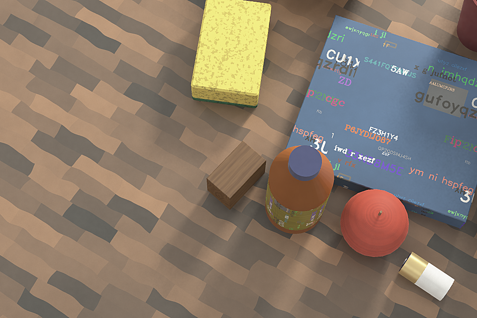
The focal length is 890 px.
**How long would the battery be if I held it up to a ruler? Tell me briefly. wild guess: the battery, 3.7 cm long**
About 5.1 cm, I think.

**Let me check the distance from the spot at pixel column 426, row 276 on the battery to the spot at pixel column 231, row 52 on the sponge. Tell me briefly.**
Roughly 31 cm in a straight line.

